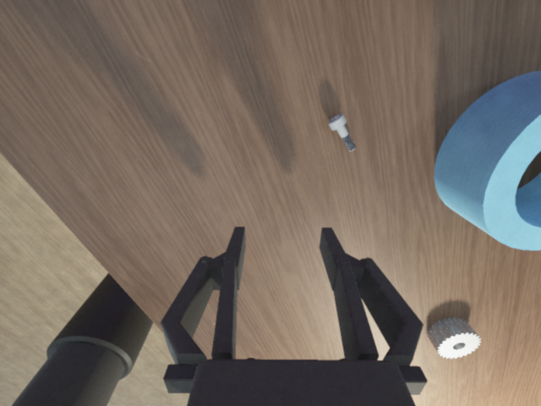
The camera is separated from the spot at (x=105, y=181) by 18.5 centimeters.
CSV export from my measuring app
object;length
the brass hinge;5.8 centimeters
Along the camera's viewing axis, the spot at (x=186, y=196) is 19.3 centimeters out.
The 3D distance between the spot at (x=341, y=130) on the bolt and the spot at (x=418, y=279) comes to 18.4 centimeters.
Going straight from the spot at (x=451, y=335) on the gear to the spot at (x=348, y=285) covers 23.1 centimeters.
